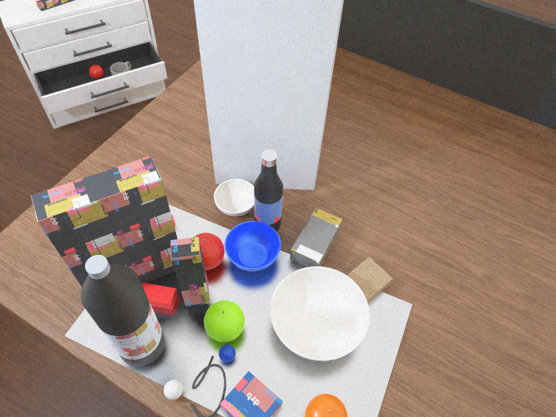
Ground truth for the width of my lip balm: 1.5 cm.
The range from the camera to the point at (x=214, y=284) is 98.5 cm.
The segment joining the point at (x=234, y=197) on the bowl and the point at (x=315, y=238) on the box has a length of 23.1 cm.
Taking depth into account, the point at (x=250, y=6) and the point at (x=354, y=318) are 59.9 cm apart.
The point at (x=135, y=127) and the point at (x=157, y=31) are 180.4 cm apart.
